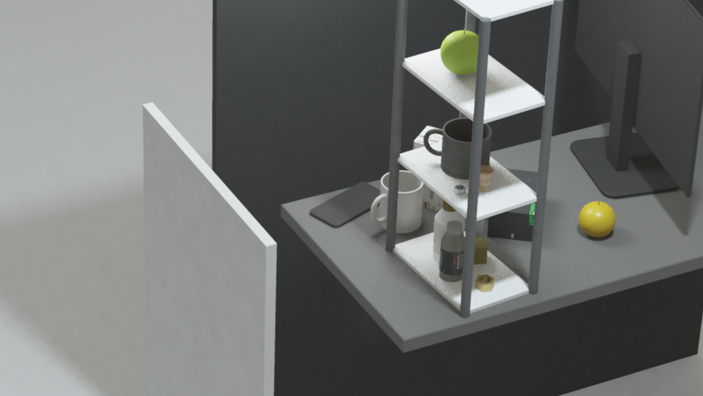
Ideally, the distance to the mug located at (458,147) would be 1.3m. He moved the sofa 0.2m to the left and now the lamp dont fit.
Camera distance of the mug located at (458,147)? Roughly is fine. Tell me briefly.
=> About 4.6m from the camera.
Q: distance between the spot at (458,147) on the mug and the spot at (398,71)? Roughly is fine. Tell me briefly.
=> My estimate is 0.2m.
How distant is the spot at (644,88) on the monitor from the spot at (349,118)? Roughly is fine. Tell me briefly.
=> My estimate is 0.7m.
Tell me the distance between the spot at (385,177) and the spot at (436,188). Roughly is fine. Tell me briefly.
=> About 0.3m apart.
